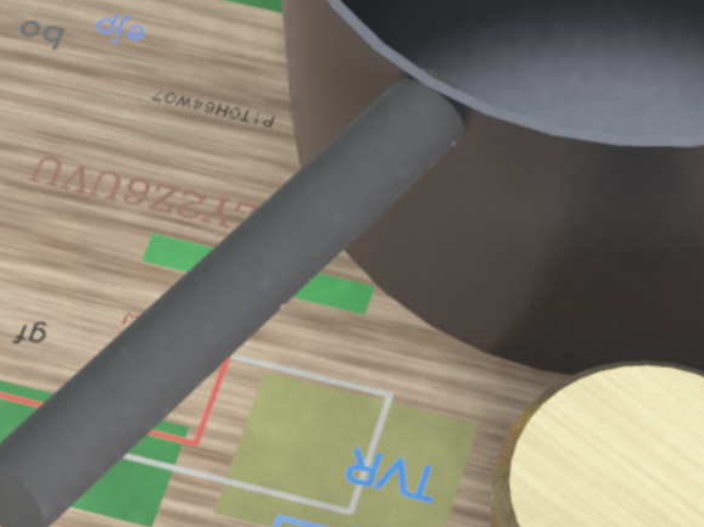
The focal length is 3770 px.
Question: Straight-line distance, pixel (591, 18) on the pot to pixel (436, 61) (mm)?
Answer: 48

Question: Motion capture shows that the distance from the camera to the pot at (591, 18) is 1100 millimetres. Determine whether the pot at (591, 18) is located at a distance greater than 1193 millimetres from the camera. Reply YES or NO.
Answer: NO

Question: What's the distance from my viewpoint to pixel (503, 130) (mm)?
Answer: 947

